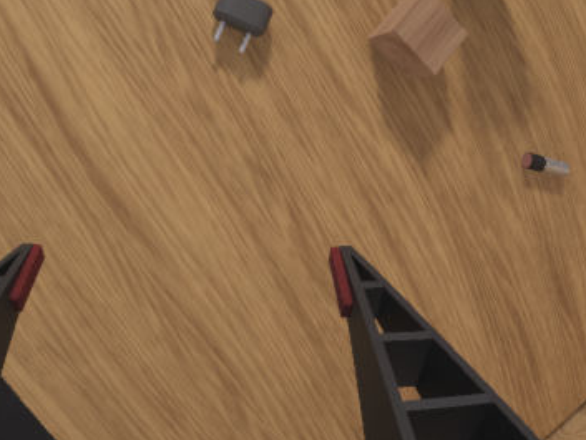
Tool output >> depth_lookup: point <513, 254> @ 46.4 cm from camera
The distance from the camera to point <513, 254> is 46.4 cm.
